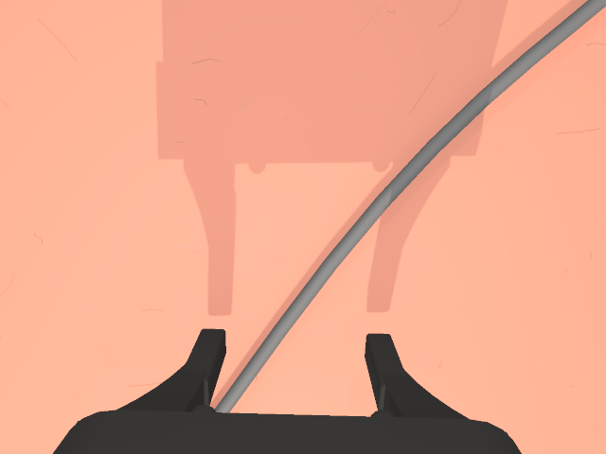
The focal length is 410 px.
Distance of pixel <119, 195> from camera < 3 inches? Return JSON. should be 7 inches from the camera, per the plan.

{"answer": false}

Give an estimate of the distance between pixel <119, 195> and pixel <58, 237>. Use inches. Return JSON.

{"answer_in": 1}

